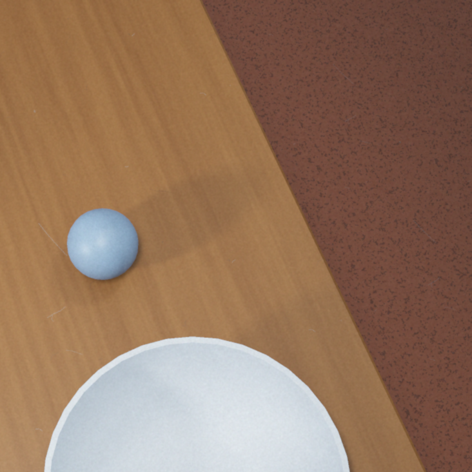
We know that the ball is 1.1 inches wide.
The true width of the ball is 1.1 inches.
